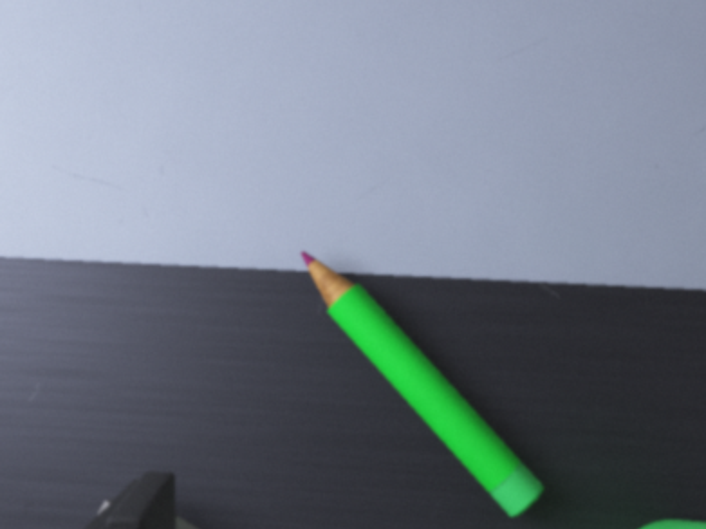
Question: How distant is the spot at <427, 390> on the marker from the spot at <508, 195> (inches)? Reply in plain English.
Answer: I get 3.4 inches.

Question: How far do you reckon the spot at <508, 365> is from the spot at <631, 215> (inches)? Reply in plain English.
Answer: Looks like 3.1 inches.

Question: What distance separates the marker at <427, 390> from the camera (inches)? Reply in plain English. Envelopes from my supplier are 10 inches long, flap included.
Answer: Around 12 inches.

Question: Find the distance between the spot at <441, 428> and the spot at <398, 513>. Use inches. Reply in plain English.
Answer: Around 1.5 inches, point to point.

